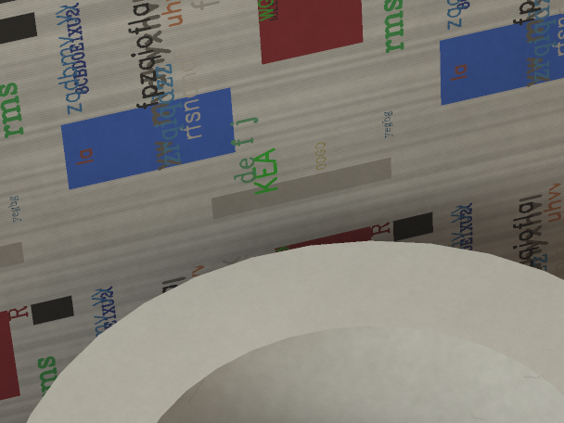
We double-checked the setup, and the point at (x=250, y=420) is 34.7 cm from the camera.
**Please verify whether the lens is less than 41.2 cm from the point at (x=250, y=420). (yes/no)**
Yes.

